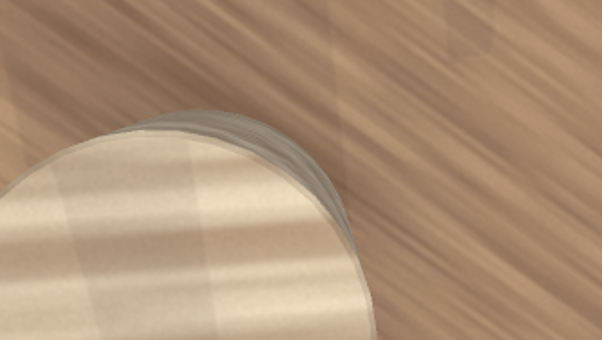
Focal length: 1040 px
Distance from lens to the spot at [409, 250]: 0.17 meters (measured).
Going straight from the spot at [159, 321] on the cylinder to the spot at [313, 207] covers 0.02 meters.
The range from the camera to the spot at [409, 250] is 0.17 meters.
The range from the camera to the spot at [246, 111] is 0.17 meters.
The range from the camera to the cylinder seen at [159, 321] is 0.12 meters.
